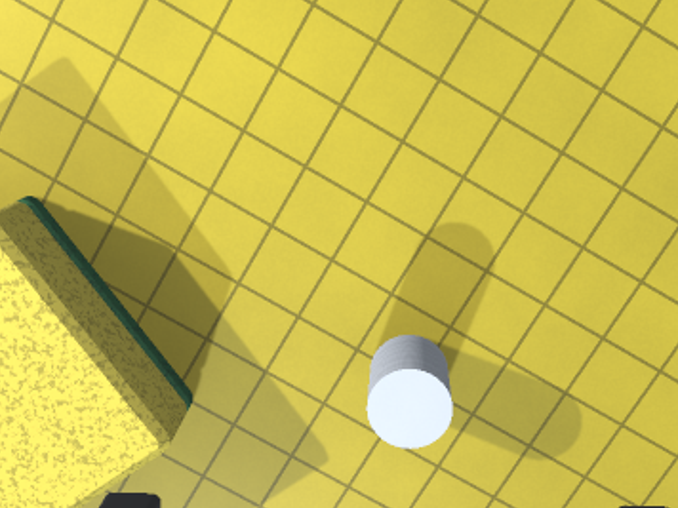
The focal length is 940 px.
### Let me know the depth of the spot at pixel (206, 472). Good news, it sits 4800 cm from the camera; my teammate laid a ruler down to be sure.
4800 cm can't be right. It looks like about 24.4 cm.

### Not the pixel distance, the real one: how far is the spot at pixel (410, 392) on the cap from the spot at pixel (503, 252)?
4.2 cm.

